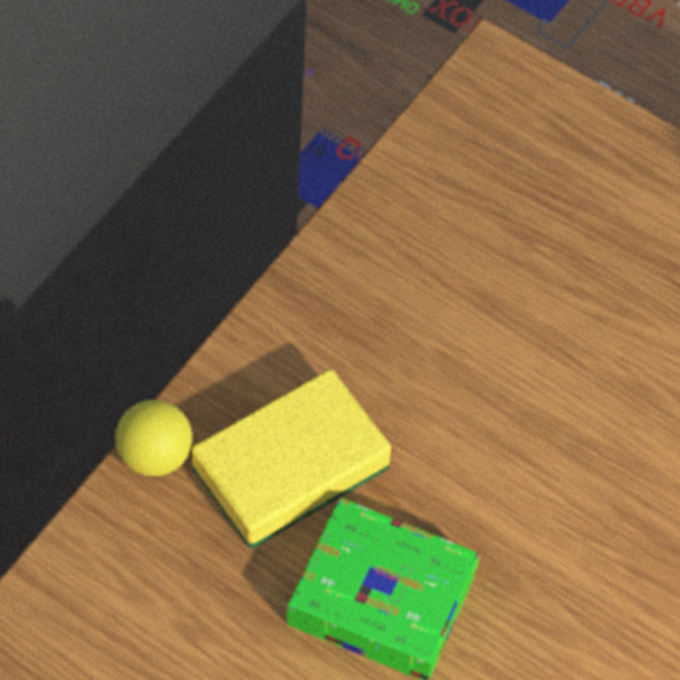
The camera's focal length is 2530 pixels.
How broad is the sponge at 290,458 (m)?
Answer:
0.07 m
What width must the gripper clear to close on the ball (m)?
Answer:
0.04 m
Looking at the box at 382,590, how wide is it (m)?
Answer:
0.08 m
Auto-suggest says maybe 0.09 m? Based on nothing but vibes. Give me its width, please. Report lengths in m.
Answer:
0.08 m
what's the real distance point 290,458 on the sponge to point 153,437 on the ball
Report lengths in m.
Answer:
0.08 m
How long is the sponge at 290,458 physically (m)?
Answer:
0.1 m
